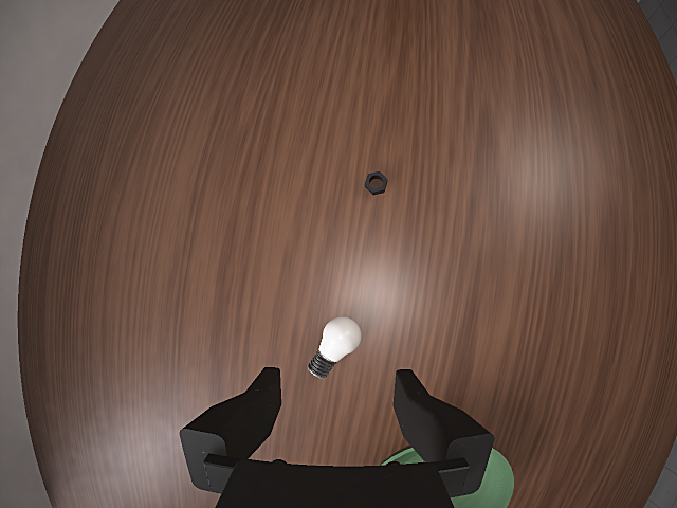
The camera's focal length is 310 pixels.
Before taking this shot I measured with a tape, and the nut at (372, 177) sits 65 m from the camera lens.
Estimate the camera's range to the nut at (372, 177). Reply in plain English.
It looks closer to 0.236 m, so I'd double-check that 65 m.

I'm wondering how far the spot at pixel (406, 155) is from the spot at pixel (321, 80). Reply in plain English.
Somewhere around 0.113 m.

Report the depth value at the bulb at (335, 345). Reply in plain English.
Roughly 0.206 m from the viewpoint.

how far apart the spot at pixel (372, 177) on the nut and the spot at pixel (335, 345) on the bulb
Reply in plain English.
They're about 0.131 m apart.

